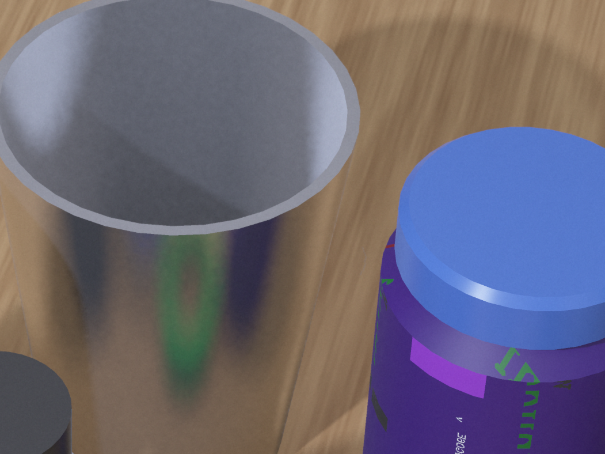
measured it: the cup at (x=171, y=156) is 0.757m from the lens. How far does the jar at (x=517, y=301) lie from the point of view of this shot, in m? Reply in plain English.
0.6m from the camera.
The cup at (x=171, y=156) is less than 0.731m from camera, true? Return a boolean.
False
